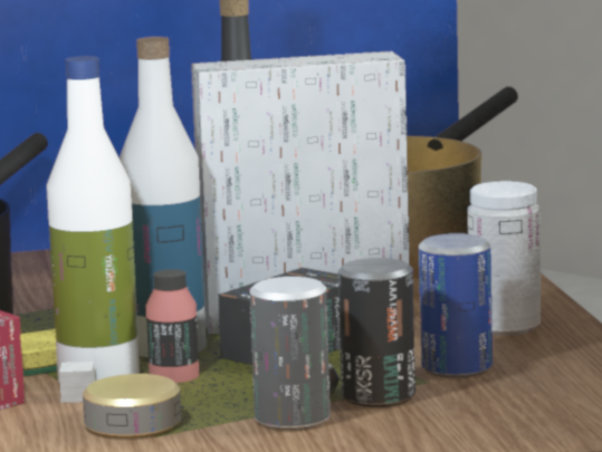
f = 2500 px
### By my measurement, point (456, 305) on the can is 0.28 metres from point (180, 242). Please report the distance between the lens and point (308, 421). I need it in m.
About 2.18 metres

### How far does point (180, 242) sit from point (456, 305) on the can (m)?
0.28 metres

